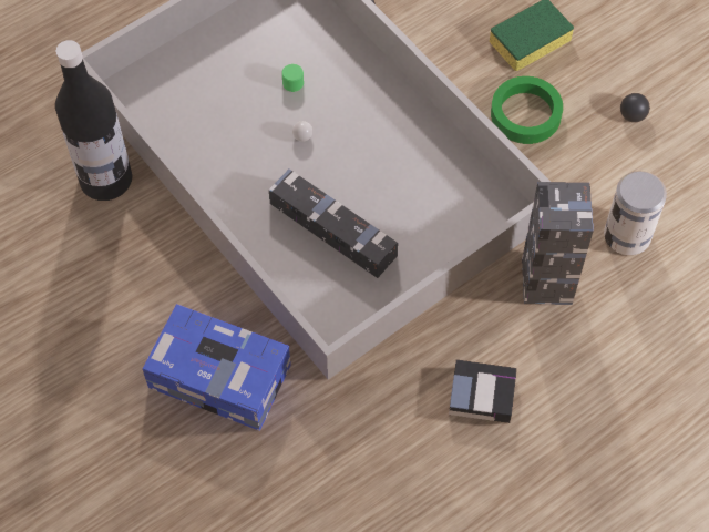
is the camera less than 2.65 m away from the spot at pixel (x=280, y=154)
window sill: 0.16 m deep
Yes
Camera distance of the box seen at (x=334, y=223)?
1.97 m
